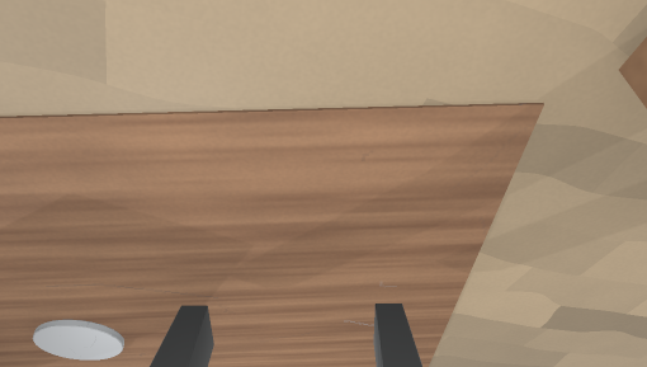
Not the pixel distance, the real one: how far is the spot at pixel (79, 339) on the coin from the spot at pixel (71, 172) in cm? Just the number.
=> 7
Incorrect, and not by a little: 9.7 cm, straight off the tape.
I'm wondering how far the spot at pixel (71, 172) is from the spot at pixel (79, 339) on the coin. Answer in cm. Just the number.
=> 9.7
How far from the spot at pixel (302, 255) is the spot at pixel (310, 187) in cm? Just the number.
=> 3.3
